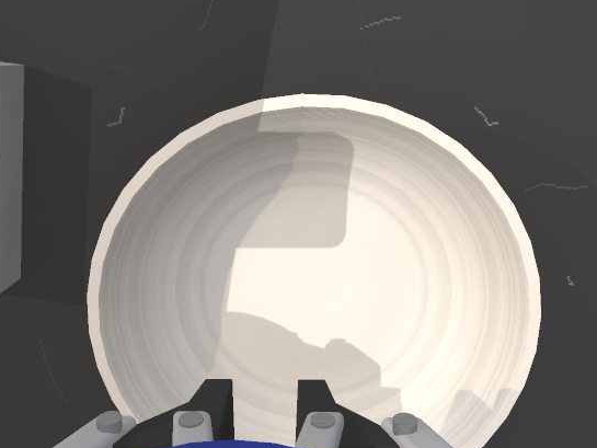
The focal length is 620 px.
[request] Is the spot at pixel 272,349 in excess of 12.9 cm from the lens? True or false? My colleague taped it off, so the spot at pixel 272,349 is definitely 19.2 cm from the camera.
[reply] true
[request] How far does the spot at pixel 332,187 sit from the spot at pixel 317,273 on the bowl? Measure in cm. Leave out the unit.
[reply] 2.6
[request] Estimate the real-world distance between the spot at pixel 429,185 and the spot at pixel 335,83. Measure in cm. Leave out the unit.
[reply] 3.9
